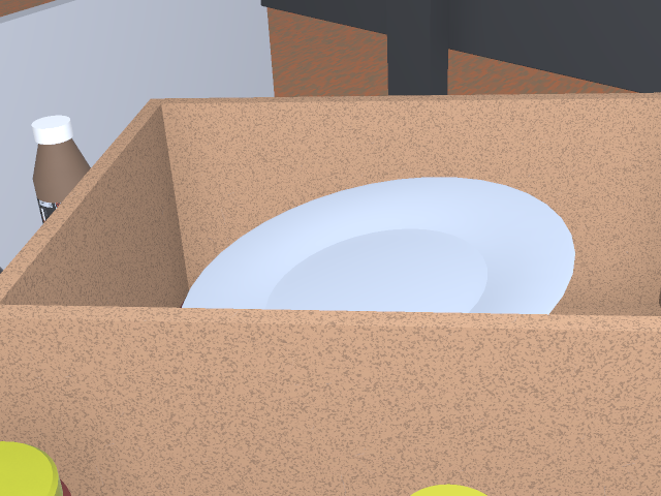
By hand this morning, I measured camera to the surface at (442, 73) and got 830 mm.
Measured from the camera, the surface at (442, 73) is 830 mm away.
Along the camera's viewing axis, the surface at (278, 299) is 565 mm out.
